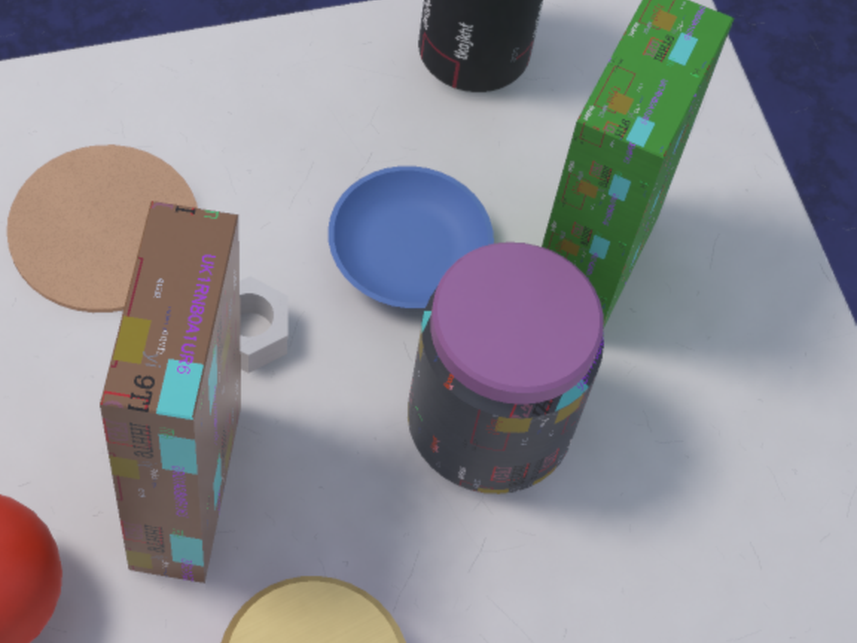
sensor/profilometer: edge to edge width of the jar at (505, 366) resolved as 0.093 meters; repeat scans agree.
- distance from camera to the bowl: 1.068 meters
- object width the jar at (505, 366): 0.093 meters
